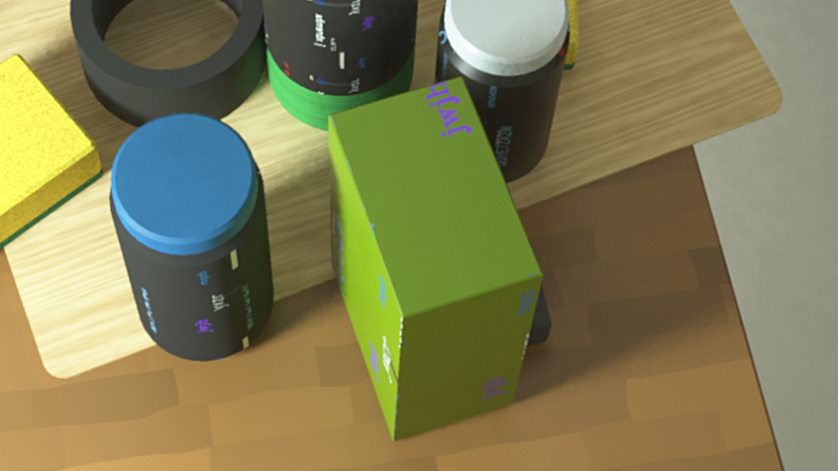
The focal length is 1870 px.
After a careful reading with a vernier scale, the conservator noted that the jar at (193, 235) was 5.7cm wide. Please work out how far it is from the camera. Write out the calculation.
True size = 5.7 cm (from the question)
Endpoints: (120, 245), (267, 228)
Apparent size = √((267 - 120)² + (245 - 228)²) = 148 px
Distance from the camera = focal length × true size / apparent size = 1870 × 5.7 / 148 = 72.0 cm
